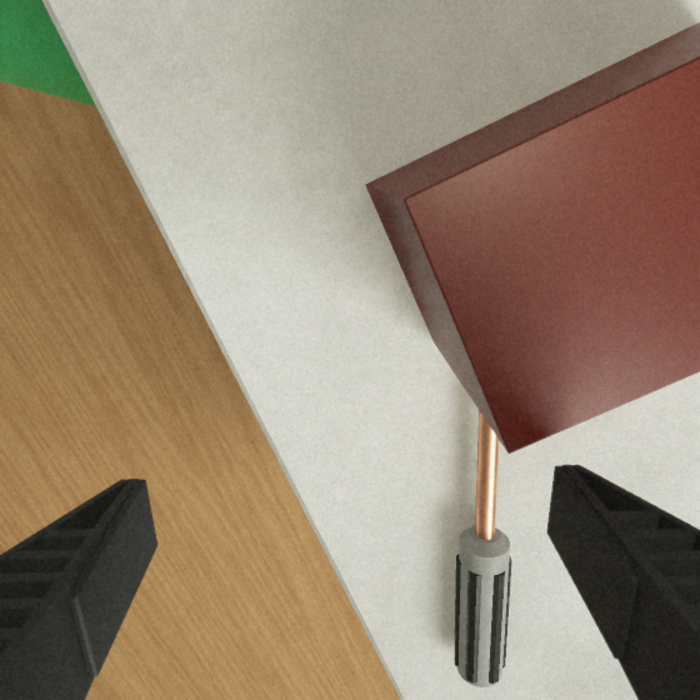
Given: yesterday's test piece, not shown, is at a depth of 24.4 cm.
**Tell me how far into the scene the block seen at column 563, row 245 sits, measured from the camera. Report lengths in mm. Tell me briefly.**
Depth: 87 millimetres.

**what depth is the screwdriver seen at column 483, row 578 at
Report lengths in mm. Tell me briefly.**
Close to 172 millimetres.

